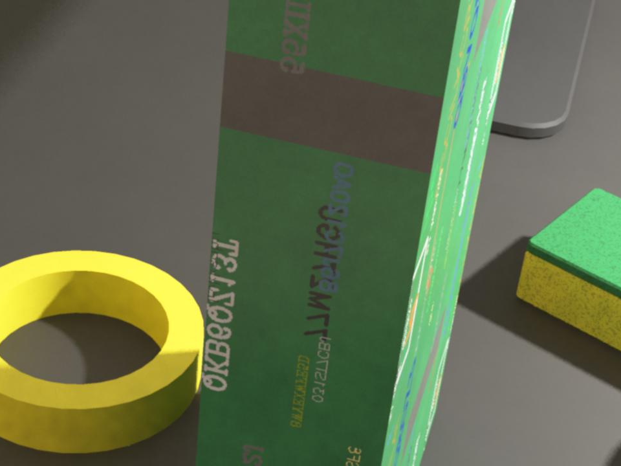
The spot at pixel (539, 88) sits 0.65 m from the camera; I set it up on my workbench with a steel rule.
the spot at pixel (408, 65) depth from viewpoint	0.261 m.
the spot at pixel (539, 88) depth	0.65 m.
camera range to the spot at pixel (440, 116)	0.265 m.
